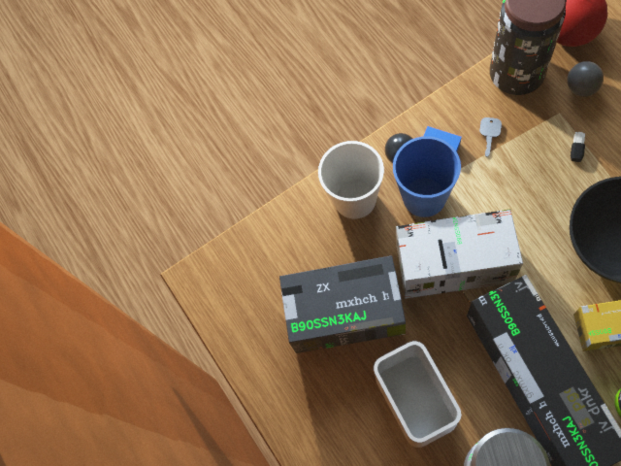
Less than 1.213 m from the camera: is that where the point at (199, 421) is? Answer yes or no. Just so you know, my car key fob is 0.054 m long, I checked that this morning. Yes
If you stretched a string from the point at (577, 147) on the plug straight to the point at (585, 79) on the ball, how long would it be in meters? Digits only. 0.083
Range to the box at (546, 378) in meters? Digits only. 0.801
